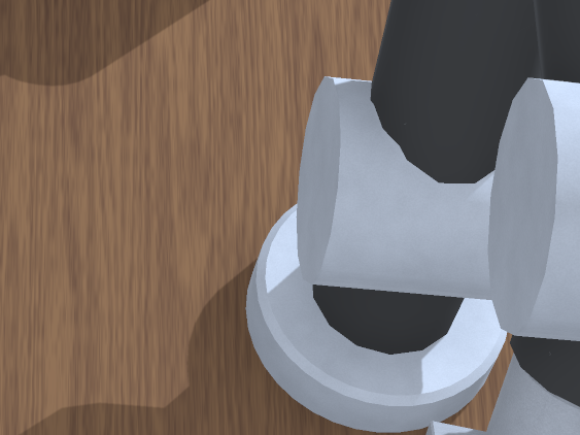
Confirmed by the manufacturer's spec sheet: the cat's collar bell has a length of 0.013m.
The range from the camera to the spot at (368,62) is 1.74m.
